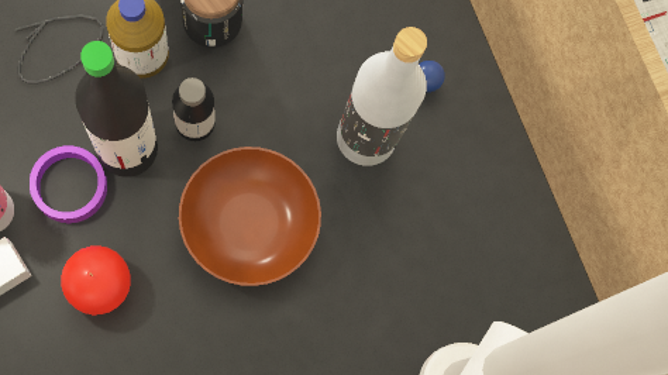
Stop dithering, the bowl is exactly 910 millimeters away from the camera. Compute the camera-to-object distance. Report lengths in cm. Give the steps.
Depth ≈ 91.0 cm (from the question)
So the depth is 91.0 cm.
